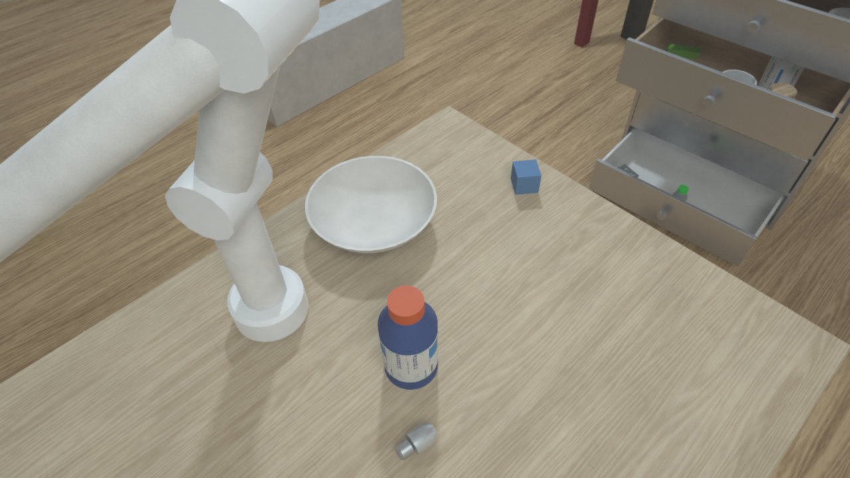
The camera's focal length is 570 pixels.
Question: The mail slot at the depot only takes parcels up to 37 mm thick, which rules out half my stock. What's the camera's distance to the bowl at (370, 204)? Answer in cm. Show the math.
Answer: Actual size ≈ 14.5 cm
Opposite edges: (305, 204), (435, 204)
Size in pixels = 435 − 305 = 130 px
Distance = focal length × actual size ÷ size in pixels = 570 × 14.5 ÷ 130 = 63.6 cm
